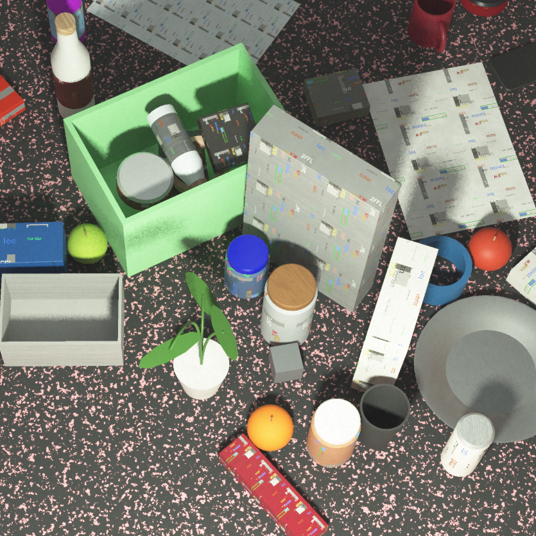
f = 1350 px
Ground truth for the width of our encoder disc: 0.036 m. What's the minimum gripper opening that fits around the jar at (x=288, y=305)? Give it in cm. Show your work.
Distance from the camera ~ 192.3 cm
Endpoints: (263, 302), (313, 308)
Size in the image = sqrt((313 - 263)**2 + (308 - 302)**2) = 50 px
True size = distance from the camera * size in the image / focal length = 192.3 * 50 / 1350 = 7.1 cm
